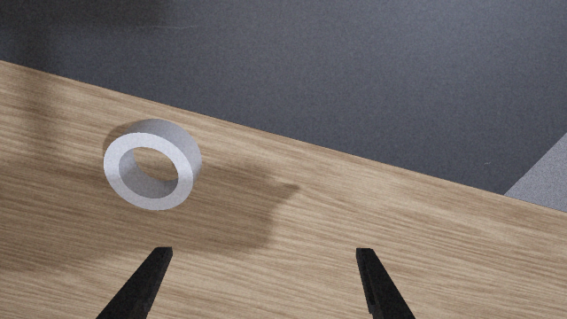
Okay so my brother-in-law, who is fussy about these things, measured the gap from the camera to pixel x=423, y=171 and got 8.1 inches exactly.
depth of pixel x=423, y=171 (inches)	8.1
